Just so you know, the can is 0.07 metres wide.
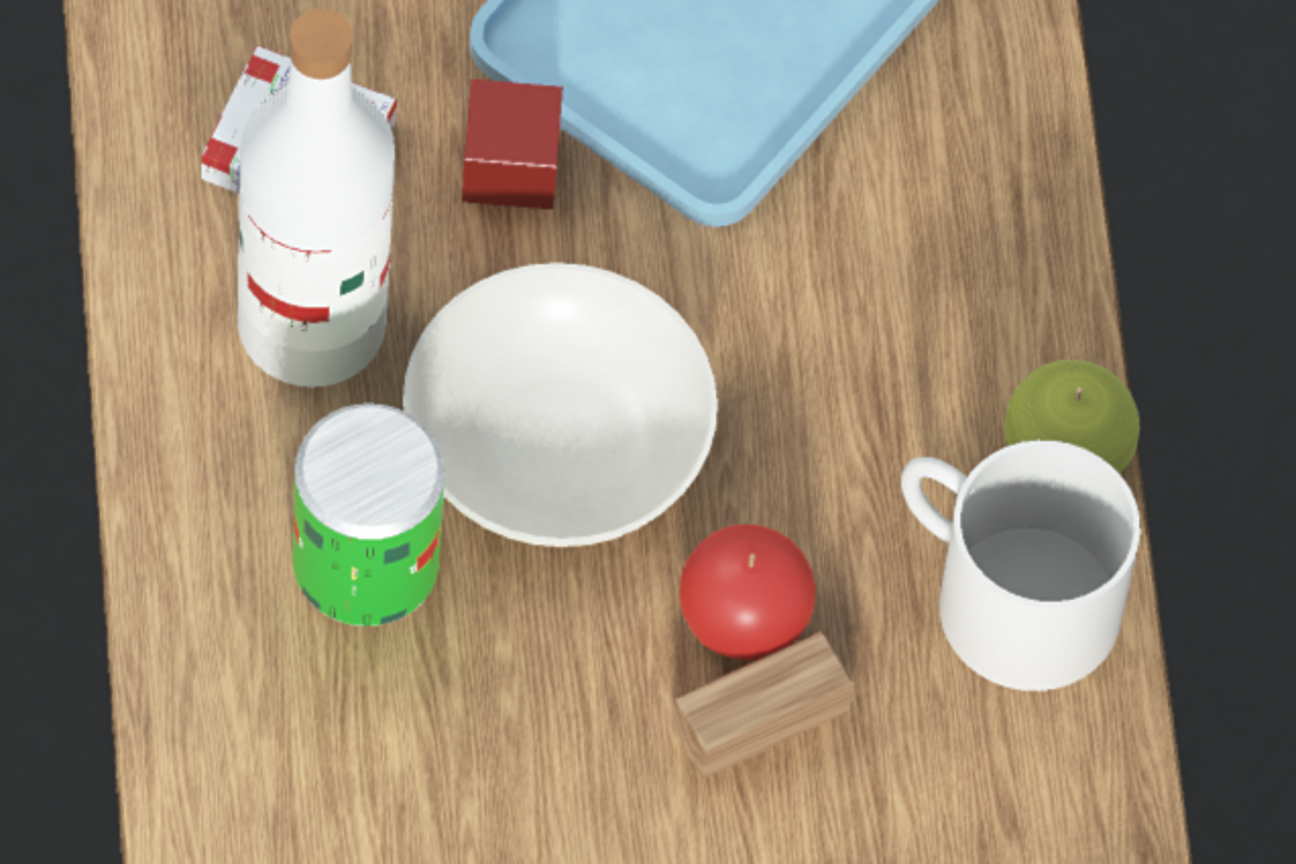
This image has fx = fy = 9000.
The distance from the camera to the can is 4.29 metres.
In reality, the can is 0.07 metres wide.
